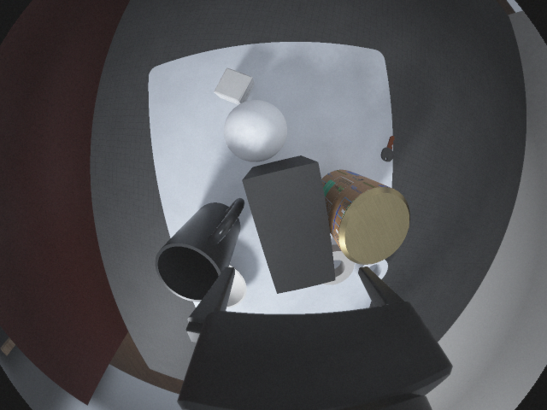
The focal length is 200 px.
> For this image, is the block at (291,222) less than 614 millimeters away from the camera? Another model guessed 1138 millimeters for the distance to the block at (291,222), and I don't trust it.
Yes.
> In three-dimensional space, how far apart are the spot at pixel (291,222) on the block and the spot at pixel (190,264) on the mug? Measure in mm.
About 133 millimeters.
